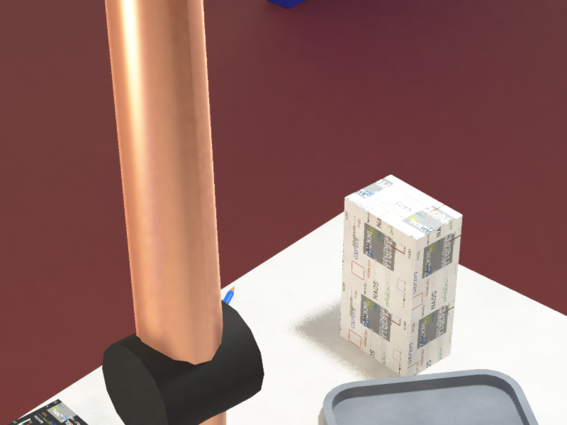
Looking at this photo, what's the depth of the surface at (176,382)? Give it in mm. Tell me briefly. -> 1162 mm, roughly.
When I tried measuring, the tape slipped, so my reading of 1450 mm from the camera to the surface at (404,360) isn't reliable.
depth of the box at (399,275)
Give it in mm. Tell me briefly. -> Around 1463 mm.
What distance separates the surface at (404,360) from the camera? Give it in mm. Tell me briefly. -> The surface at (404,360) sits about 1505 mm away.
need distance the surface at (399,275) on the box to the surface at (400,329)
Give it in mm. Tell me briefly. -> I get 59 mm.
